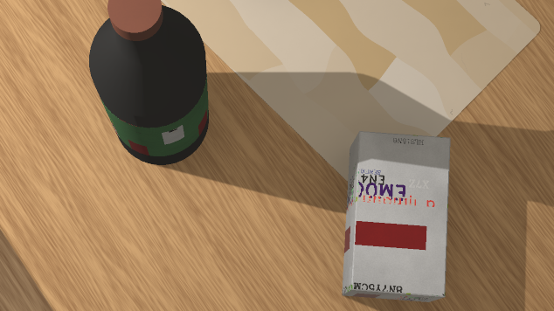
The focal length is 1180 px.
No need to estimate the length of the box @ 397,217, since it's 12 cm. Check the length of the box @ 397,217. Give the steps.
Real size ≈ 12.0 cm (as stated)
Answer: 12.0 cm
